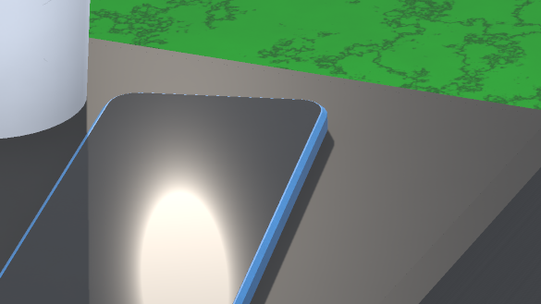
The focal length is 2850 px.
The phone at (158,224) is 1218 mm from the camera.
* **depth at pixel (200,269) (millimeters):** 1180
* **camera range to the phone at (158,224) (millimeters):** 1218
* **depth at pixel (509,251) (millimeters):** 1252
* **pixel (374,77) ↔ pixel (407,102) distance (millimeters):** 1115
